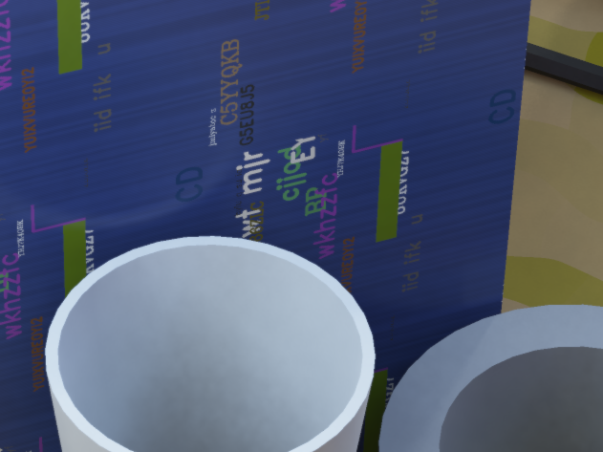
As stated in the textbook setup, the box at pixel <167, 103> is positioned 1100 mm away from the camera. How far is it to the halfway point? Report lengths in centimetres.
55 cm

